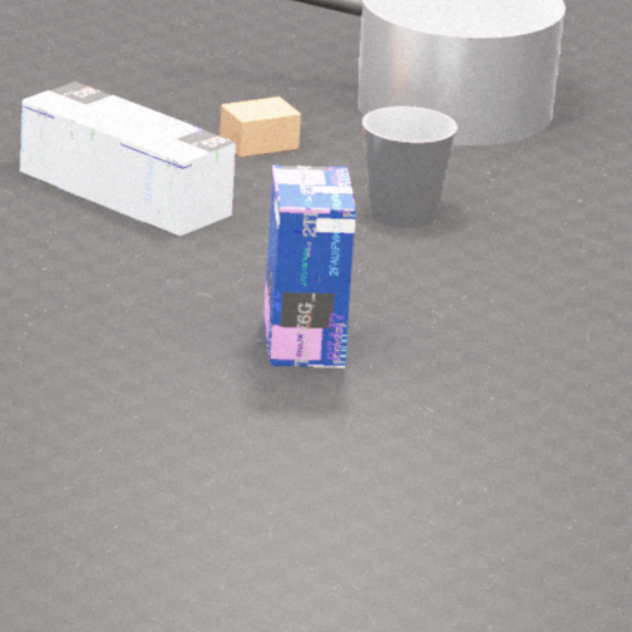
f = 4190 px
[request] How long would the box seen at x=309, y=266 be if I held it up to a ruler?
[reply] 0.17 metres
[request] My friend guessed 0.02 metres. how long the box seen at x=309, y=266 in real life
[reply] 0.17 metres
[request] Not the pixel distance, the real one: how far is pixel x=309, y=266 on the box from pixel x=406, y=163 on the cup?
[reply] 0.32 metres
